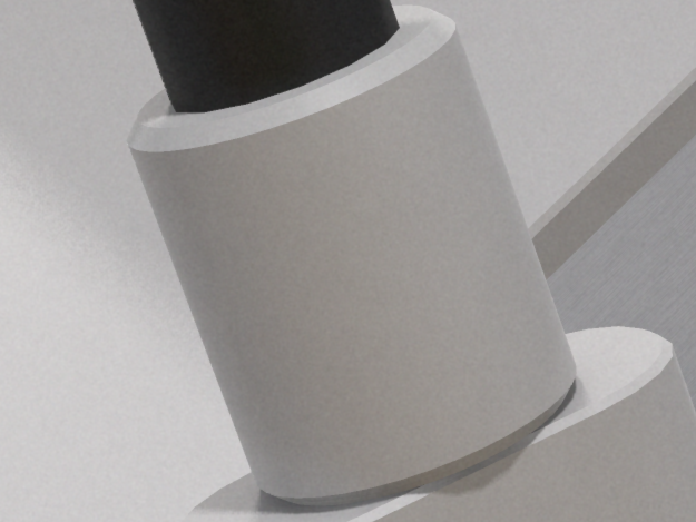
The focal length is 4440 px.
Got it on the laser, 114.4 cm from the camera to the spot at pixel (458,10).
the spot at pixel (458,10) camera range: 114.4 cm.
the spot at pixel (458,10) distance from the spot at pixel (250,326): 46.6 cm.
